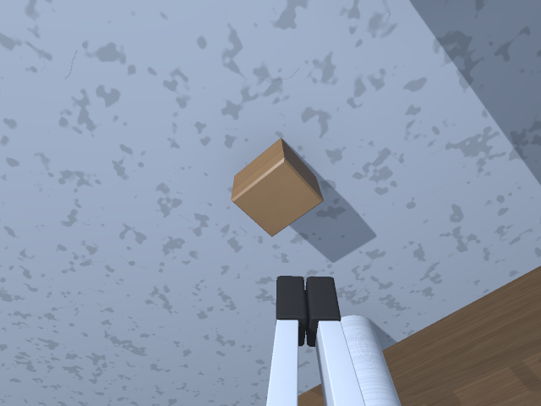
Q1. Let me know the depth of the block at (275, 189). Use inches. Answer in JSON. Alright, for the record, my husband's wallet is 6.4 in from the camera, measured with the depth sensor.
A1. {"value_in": 6.1}

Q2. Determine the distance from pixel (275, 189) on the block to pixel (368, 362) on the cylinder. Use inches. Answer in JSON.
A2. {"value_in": 5.8}

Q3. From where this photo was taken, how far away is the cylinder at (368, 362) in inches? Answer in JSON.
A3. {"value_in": 8.6}

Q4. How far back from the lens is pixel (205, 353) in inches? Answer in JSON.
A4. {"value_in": 10.8}

